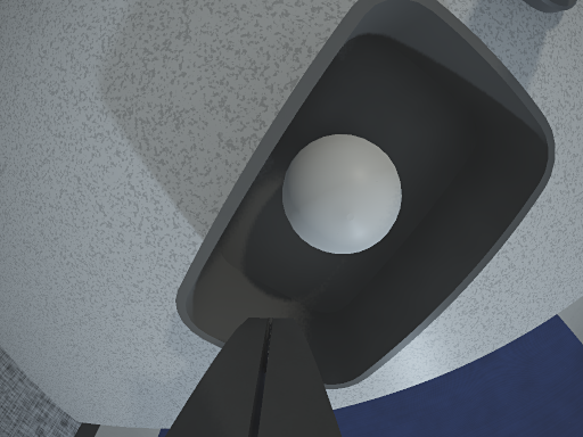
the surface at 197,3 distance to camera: 15.2 centimeters
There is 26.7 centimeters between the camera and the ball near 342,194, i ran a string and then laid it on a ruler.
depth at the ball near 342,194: 26.7 centimeters
